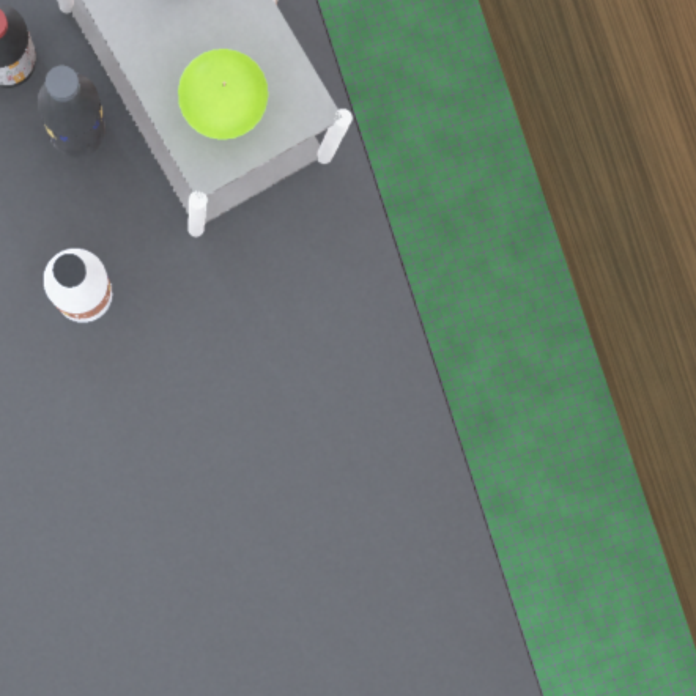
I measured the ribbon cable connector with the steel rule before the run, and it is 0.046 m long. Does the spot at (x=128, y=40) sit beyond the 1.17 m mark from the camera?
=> yes
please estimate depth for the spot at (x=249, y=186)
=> Somewhere near 1.77 m.
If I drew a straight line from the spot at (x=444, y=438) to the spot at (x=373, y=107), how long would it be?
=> Roughly 0.78 m in a straight line.
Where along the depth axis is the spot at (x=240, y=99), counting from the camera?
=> Around 1.5 m.
